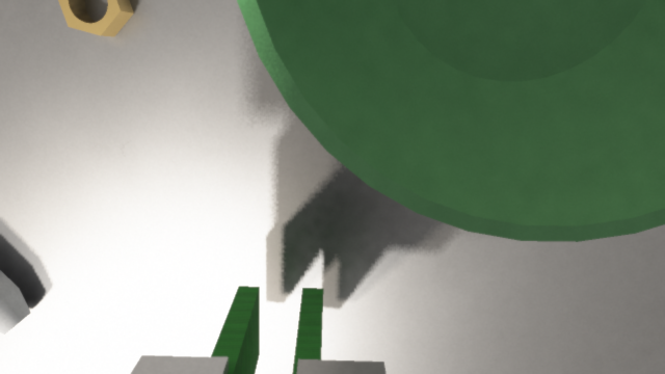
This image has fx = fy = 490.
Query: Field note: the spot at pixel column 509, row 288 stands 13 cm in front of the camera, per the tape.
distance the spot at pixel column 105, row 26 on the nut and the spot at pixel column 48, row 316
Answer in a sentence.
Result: I get 8.4 cm.
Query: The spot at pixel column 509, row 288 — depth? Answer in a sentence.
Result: You said it's 13 cm.
